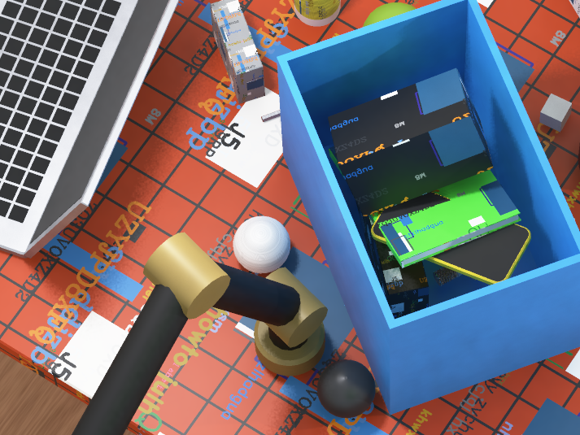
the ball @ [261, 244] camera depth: 11.5 ft
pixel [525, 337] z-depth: 11.3 ft
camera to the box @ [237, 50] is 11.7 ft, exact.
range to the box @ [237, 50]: 11.7 ft
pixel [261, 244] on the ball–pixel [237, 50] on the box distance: 0.7 ft
